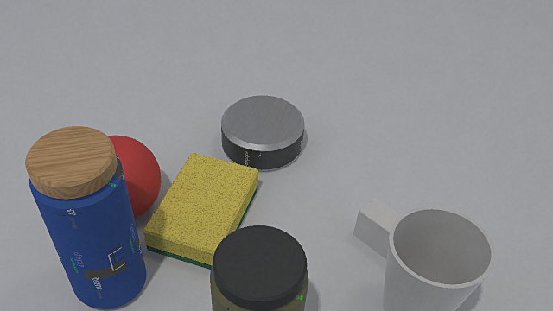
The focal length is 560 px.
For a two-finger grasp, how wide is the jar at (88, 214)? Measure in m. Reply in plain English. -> It's about 0.061 meters across.
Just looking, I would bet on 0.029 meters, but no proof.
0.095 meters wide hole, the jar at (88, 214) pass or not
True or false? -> true
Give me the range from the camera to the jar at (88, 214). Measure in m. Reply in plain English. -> Approximately 0.377 meters.
